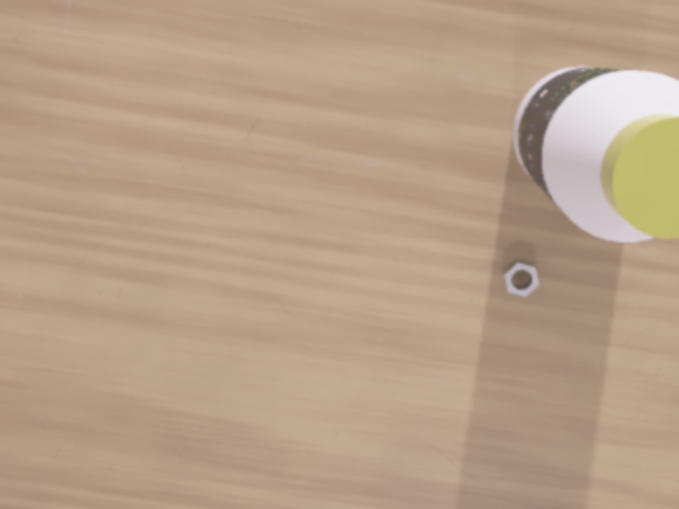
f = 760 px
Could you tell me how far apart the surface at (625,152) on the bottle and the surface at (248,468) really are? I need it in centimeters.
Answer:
23.3
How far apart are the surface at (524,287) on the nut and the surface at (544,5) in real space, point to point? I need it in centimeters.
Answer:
11
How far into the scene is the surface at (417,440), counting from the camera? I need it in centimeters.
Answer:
33.4
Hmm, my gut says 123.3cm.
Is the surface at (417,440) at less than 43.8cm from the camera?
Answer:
yes
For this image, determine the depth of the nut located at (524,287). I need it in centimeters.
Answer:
30.7
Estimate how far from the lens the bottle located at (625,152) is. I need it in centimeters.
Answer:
18
